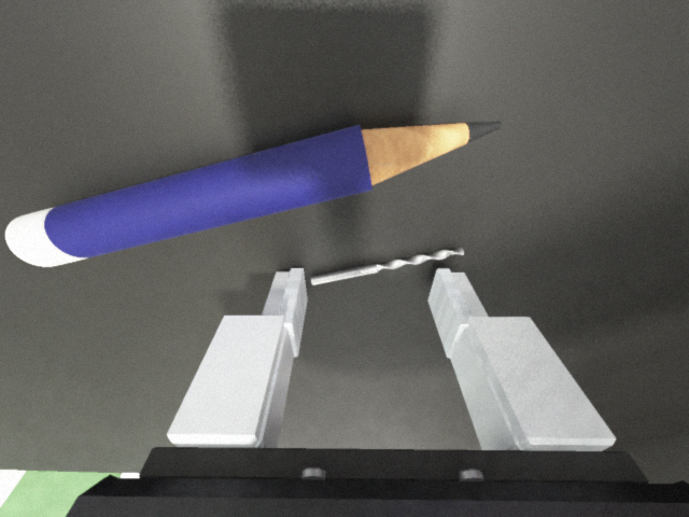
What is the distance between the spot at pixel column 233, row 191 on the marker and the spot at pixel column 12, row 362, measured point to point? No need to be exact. Estimated: 20 cm.
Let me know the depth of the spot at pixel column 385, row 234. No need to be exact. The camera is 10 cm from the spot at pixel column 385, row 234.
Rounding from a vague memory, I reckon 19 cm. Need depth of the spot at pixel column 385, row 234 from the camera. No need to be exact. Somewhere near 10 cm.
